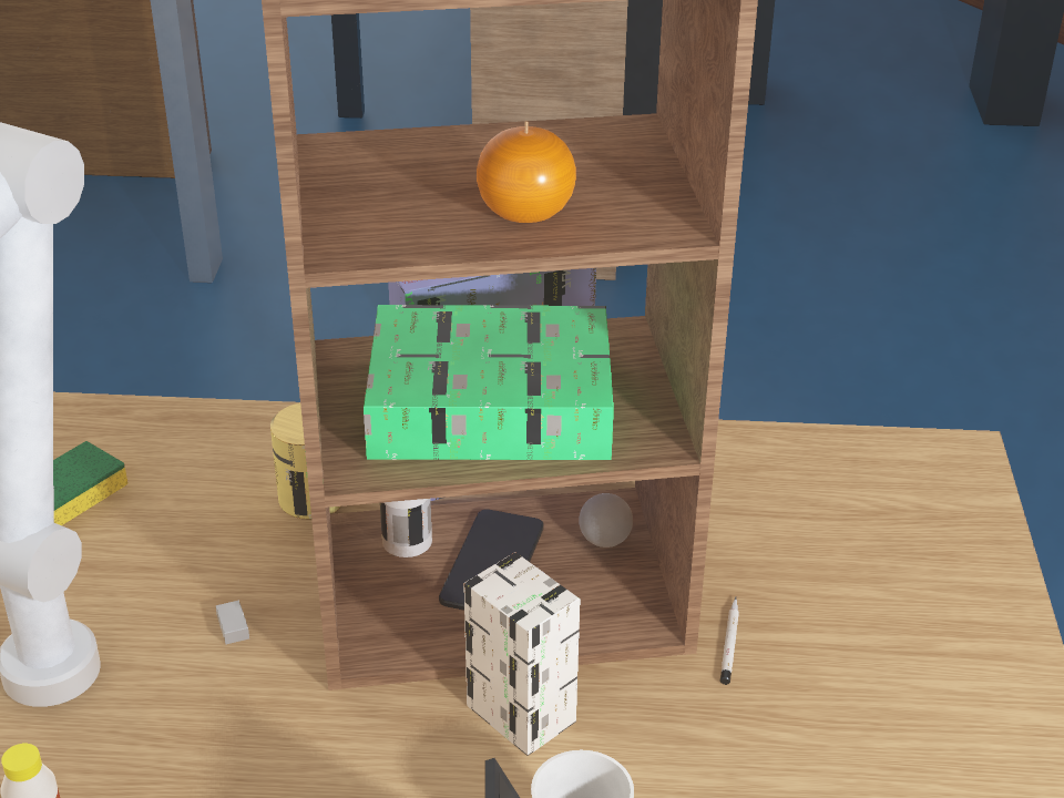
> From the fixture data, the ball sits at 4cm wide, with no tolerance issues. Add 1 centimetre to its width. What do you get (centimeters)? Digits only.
5
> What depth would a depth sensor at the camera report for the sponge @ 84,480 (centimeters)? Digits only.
125
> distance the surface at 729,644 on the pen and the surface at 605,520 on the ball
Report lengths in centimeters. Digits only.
13
